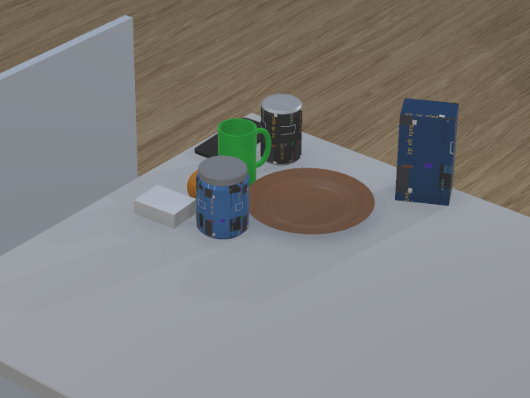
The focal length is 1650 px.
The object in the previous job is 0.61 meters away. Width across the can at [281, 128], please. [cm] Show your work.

Distance from the camera ~ 293.6 cm
Opposite edges: (266, 129), (301, 129)
Size in the image = 301 - 266 = 35 px
True size = distance from the camera * size in the image / focal length = 293.6 * 35 / 1650 = 6.2 cm
